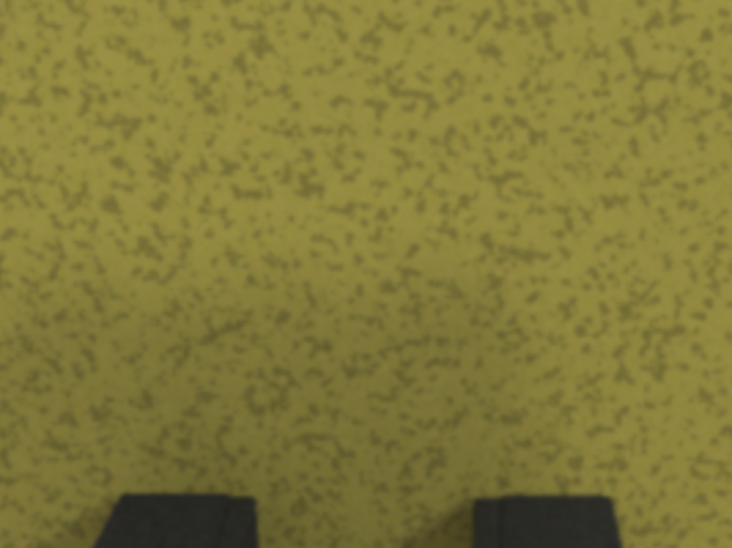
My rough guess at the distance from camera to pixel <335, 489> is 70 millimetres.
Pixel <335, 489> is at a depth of 108 millimetres.
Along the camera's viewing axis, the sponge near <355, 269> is 100 millimetres out.
